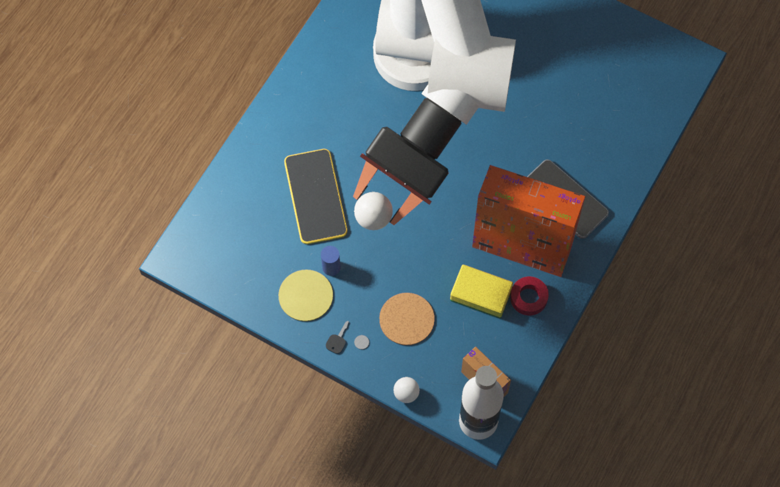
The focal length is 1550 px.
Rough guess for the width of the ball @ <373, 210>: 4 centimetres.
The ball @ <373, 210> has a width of 6 centimetres.
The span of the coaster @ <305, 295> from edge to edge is 9 centimetres.
